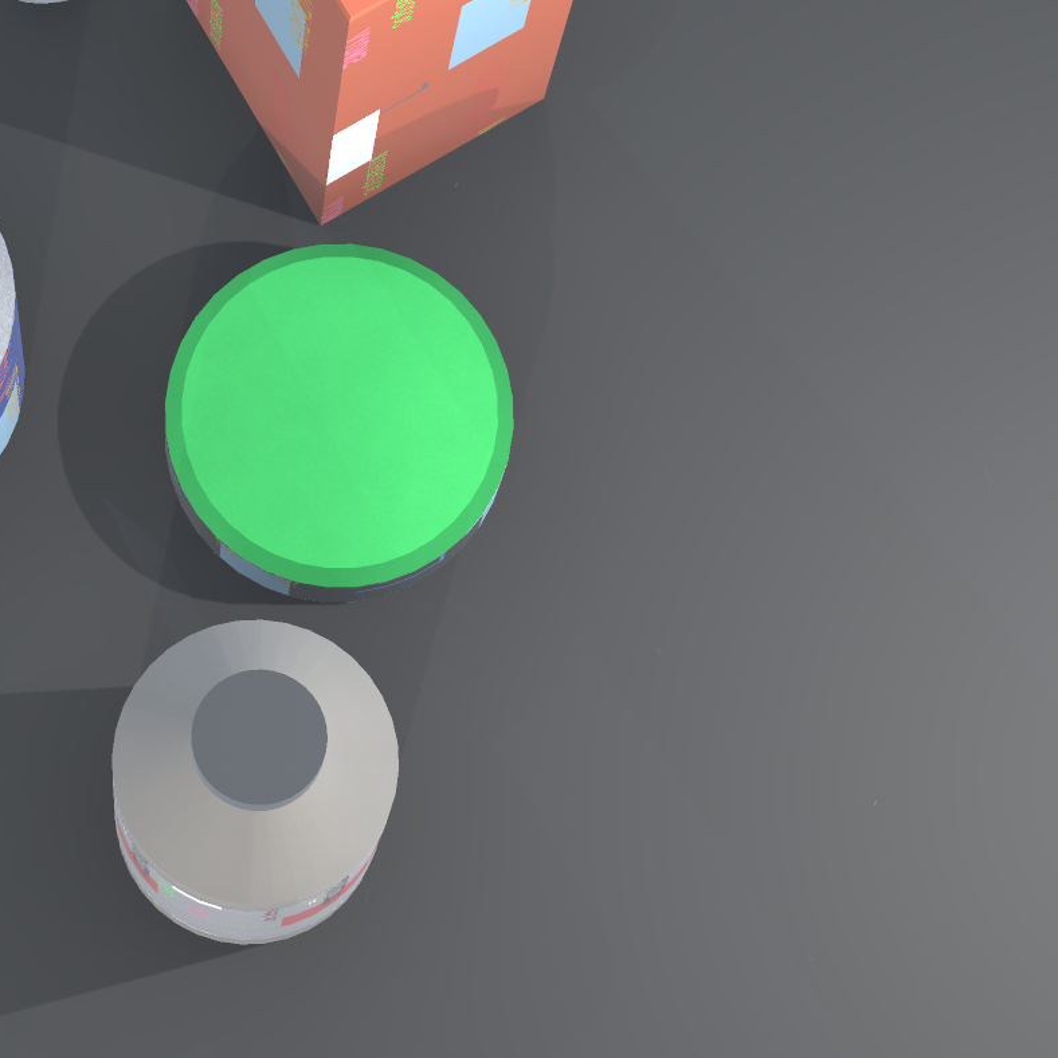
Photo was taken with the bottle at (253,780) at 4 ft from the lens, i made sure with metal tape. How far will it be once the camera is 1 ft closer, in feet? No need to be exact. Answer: 3 ft
